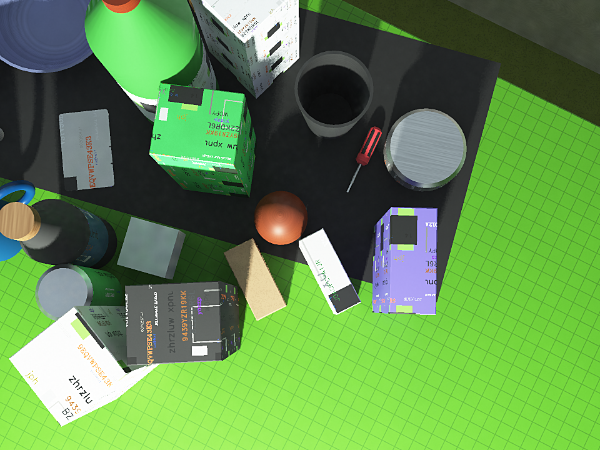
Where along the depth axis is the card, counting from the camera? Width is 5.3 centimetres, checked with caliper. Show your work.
Physical size ≈ 5.3 cm, as given
Edge pixels: (62, 152), (110, 148)
Apparent size = sqrt((110 - 62)^2 + (152 - 148)^2) = 48 px
Focal length ≈ 820 px
Distance from the camera = focal length * physical size / apparent size = 820 * 5.3 / 48 = 90.5 cm
